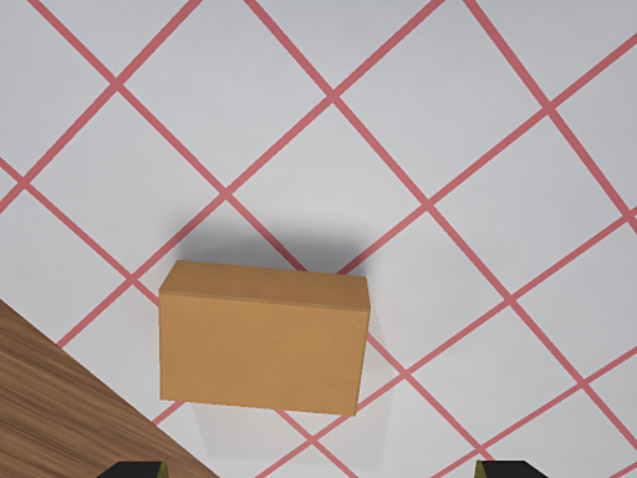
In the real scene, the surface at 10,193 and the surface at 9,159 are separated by 1.3 cm, point to point.
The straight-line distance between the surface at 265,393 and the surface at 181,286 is 5.1 cm.
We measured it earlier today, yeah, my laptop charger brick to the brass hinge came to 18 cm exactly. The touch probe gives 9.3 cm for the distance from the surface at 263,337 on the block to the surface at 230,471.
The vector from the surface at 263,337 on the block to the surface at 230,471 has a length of 9.3 cm.
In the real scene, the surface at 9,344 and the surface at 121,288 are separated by 5.7 cm, point to point.
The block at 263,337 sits 19.5 cm from the camera.
